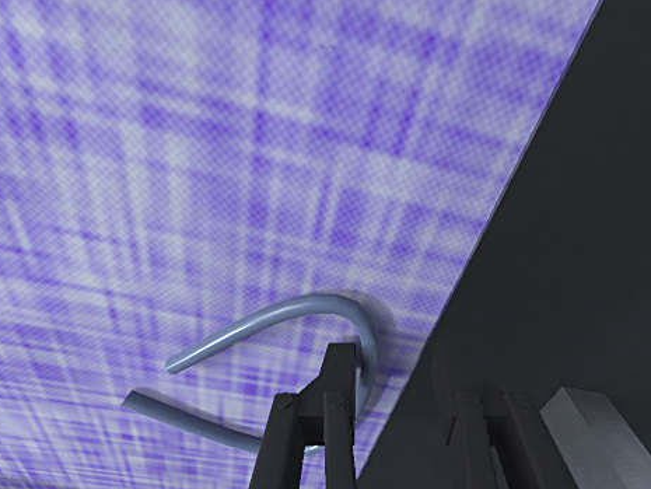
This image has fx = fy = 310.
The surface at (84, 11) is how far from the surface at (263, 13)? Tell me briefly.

Around 3.8 cm, point to point.

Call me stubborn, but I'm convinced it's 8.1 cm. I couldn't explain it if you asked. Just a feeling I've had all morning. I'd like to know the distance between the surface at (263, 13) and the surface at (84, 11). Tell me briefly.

Approximately 3.8 cm.

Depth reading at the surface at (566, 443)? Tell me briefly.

Looks like 95.3 cm.

